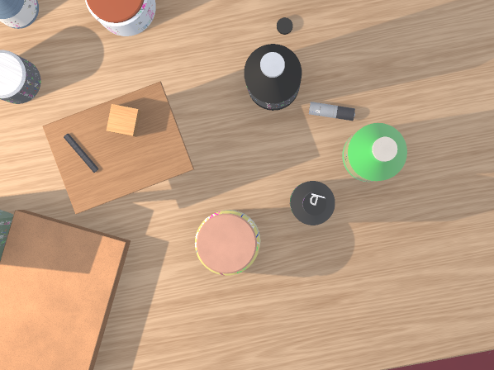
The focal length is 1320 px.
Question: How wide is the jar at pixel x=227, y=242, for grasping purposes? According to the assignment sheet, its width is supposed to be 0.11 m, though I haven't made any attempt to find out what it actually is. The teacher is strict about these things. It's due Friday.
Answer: Approx. 0.09 m

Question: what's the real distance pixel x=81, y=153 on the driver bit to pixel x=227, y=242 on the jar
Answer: Approx. 0.23 m

